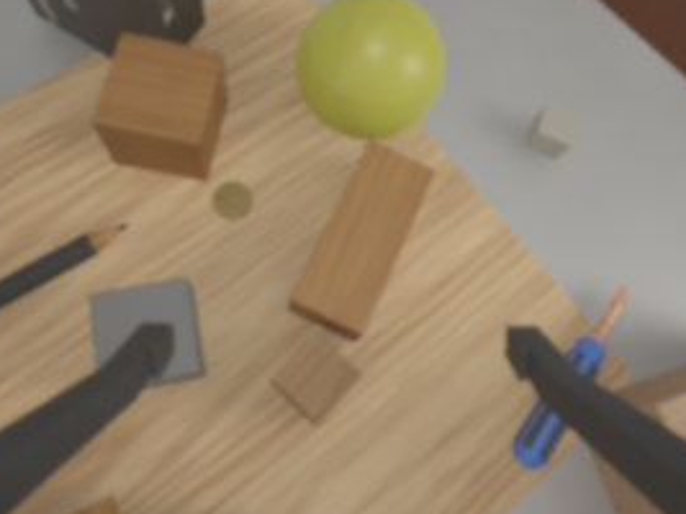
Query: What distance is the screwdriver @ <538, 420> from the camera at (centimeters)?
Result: The camera is separated from the screwdriver @ <538, 420> by 26 cm.
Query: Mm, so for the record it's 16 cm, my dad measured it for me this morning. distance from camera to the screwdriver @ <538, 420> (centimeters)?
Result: The z-distance from the camera to the screwdriver @ <538, 420> is 16 cm.
